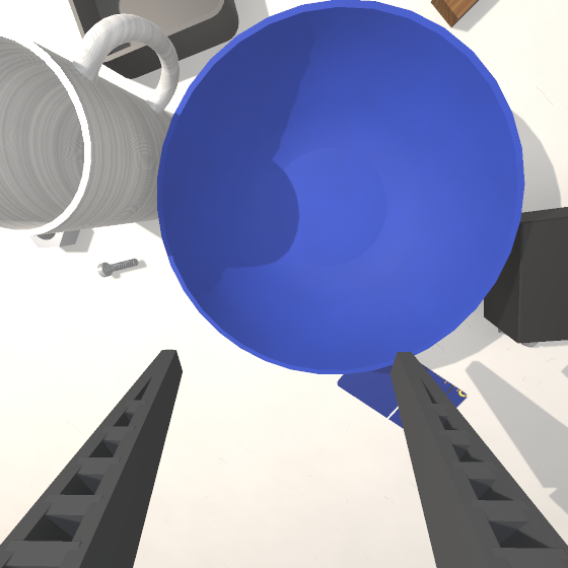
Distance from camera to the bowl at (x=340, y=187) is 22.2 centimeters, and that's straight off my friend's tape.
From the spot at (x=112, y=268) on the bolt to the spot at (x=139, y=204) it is 9.1 centimeters.
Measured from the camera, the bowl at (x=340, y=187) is 22.2 centimeters away.
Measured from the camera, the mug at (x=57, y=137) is 21.1 centimeters away.
